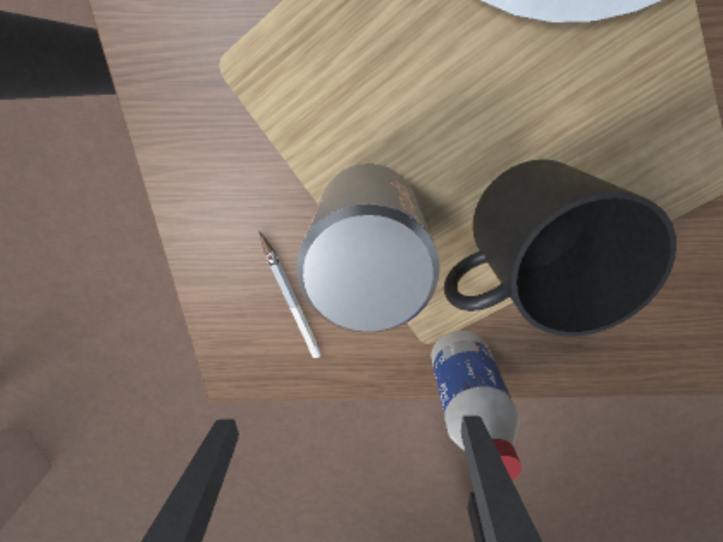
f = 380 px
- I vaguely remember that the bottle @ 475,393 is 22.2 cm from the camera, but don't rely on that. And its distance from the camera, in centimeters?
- ~26.9 cm
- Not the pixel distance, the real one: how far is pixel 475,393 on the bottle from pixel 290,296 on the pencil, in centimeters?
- ~16.4 cm
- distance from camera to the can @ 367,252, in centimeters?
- ~18.8 cm
